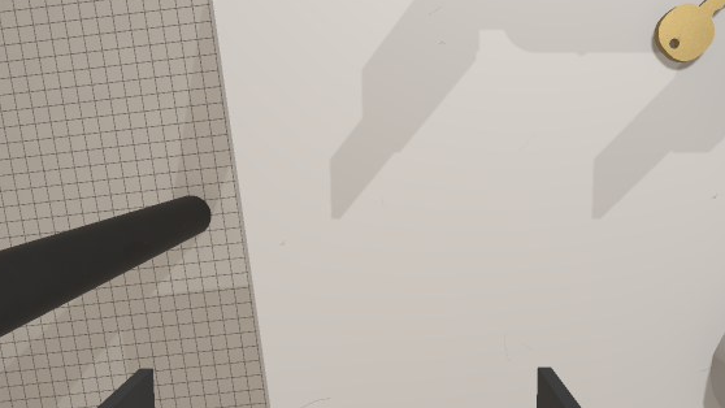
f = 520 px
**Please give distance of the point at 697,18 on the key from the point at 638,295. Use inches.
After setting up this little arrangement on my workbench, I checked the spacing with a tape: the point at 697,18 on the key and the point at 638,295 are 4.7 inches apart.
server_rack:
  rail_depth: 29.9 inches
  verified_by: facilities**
4.7 inches.

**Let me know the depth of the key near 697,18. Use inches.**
Approx. 8.2 inches.

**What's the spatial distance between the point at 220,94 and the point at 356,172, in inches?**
Approx. 41.5 inches.

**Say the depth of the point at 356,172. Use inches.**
Approx. 8.9 inches.

